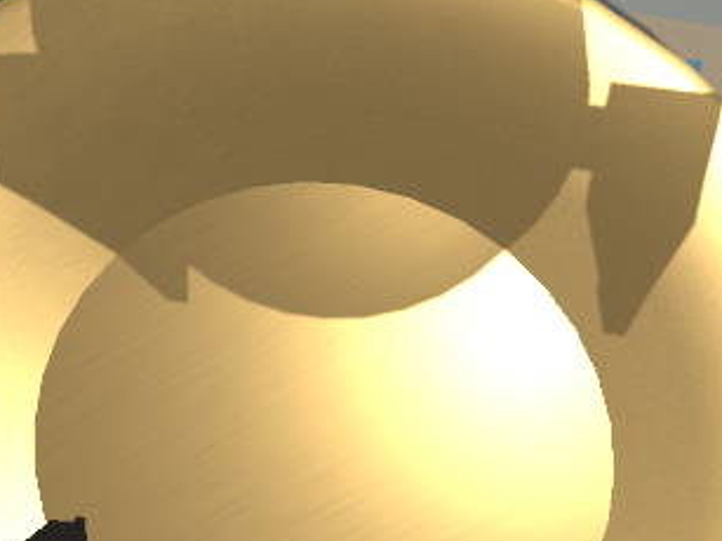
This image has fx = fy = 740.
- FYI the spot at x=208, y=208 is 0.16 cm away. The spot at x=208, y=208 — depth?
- I think there's been a mix-up: it looks like 0.161 m, not 0.16 cm.
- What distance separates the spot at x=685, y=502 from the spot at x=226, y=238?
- around 0.114 m
